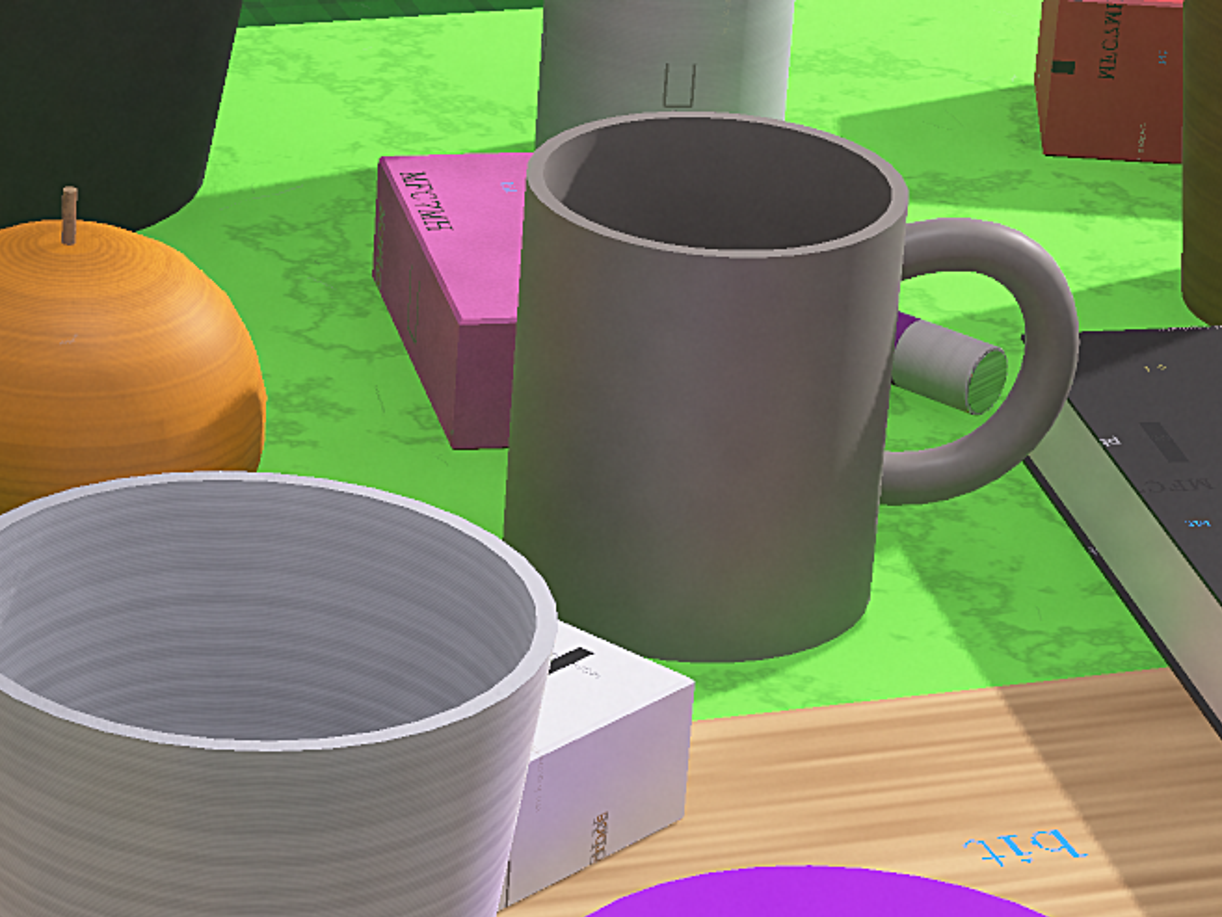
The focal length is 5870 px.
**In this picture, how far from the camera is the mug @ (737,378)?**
103.4 centimetres.

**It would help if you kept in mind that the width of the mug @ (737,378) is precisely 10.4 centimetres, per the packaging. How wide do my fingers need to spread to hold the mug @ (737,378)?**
10.4 centimetres.

